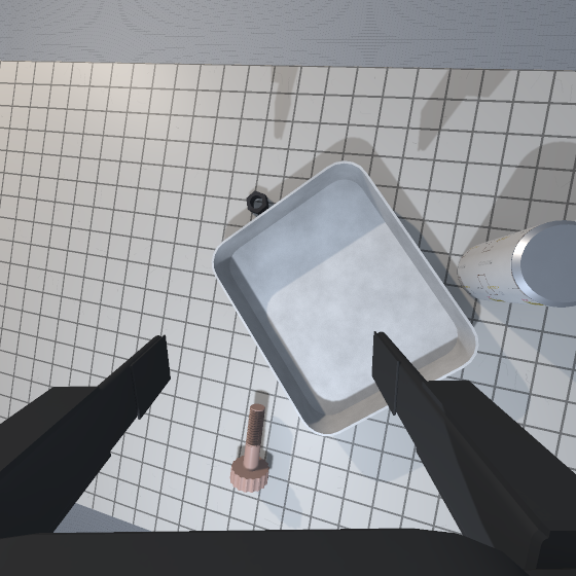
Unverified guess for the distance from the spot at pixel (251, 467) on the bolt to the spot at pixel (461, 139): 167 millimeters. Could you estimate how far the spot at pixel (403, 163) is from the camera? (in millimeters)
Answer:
approx. 354 millimeters
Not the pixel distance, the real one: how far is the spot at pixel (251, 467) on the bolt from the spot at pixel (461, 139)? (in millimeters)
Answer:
approx. 466 millimeters
